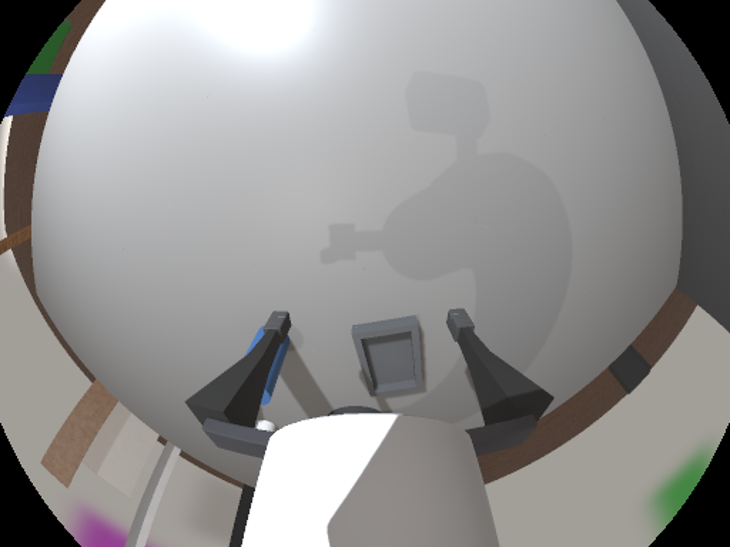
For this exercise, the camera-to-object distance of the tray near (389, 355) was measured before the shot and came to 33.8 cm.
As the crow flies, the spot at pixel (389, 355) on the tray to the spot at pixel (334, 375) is 9.8 cm.
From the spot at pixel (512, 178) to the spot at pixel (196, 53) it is 41.9 cm.
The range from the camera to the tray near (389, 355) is 33.8 cm.
